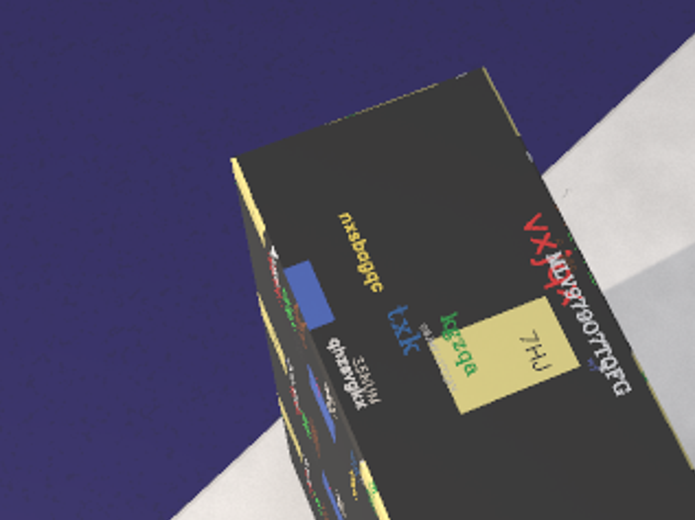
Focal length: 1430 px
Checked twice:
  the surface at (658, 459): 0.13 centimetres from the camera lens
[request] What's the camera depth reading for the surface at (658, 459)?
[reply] I think there's been a mix-up: it looks like 27 centimetres, not 0.13 centimetres.
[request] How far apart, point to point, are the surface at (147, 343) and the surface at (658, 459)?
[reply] 98.9 centimetres.
